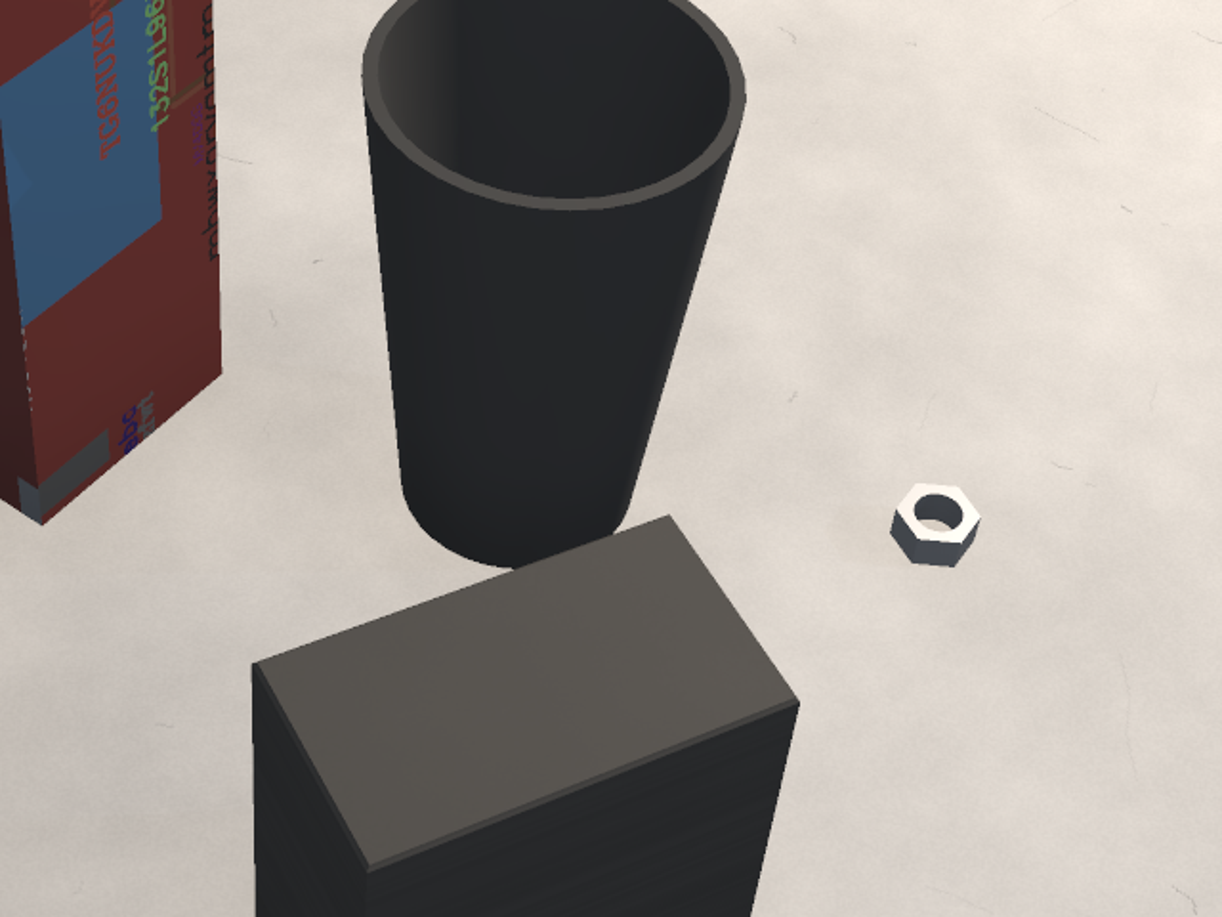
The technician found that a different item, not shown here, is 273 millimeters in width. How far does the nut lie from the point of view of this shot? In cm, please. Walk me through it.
Actual size ~ 1.8 cm
Edge pixels: (894, 515), (974, 535)
Size in pixels = sqrt((974 - 894)**2 + (535 - 515)**2) = 82 px
Focal length ~ 2750 px
Depth = focal length * actual size / size in pixels = 2750 * 1.8 / 82 = 60.4 cm
